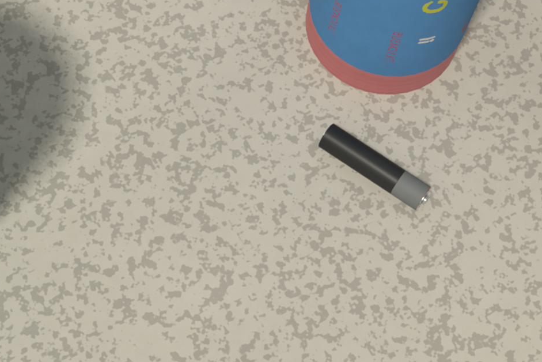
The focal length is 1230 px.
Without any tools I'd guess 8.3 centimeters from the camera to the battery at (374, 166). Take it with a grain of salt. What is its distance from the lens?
45.4 centimeters
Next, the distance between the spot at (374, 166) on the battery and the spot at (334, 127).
2.1 centimeters
